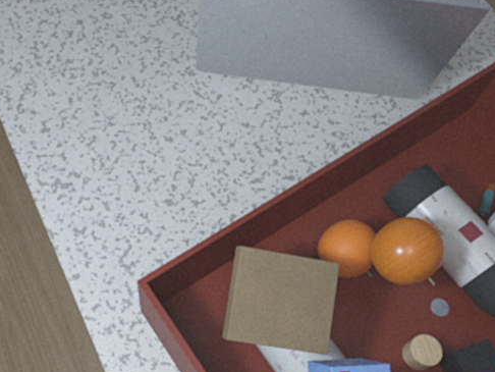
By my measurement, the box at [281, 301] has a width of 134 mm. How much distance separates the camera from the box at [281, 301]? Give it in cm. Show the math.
Actual size ≈ 13.4 cm, as given
Endpoints: (229, 292), (334, 308)
Size in the image = √((334 - 229)² + (308 - 292)²) = 106 px
Focal length ≈ 590 px
Distance from the camera = focal length × actual size / size in the image = 590 × 13.4 / 106 = 74.6 cm
